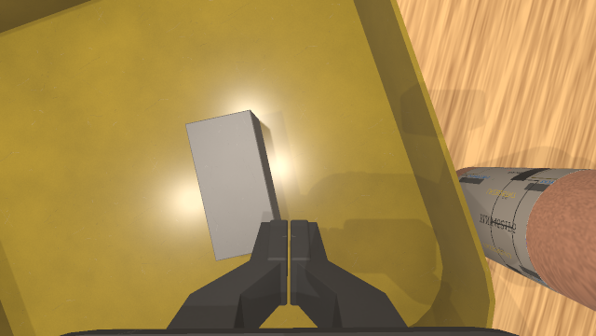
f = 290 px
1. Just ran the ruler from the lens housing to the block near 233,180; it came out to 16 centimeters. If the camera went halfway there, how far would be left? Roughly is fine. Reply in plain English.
That would be 8 centimeters.
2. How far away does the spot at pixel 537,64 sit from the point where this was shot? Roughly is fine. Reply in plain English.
The depth is 20 centimeters.
